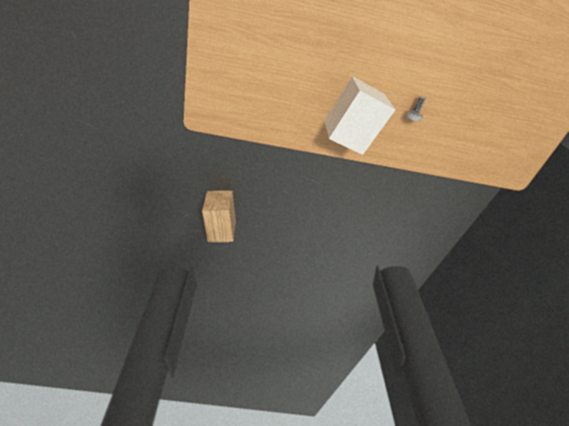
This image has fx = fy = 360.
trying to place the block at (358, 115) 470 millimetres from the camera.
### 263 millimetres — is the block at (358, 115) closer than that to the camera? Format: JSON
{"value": false}

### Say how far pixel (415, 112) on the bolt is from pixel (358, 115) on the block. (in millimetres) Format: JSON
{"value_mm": 86}

